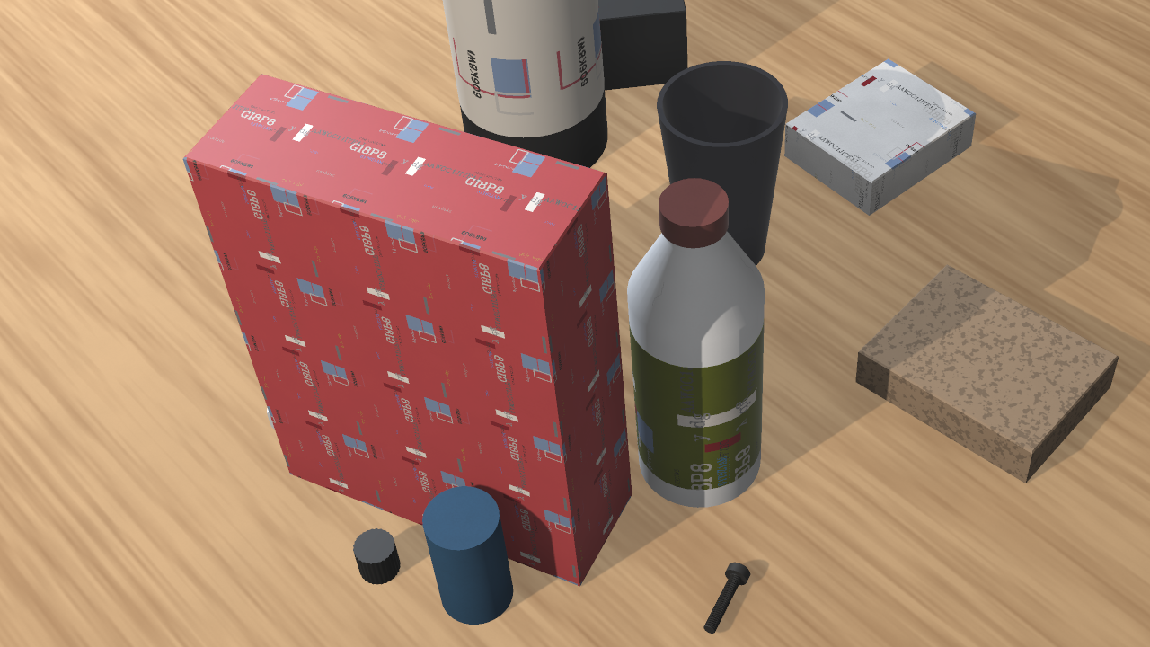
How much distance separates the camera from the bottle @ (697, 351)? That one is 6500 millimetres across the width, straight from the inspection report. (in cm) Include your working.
6500 millimetres can't be right, so I'll go by the picture.
Physical size ≈ 6.0 cm
Endpoints: (631, 342), (763, 342)
Apparent size = 763 - 631 = 132 px
Focal length ≈ 1620 px
Depth = focal length × physical size / apparent size = 1620 × 6.0 / 132 = 73.6 cm
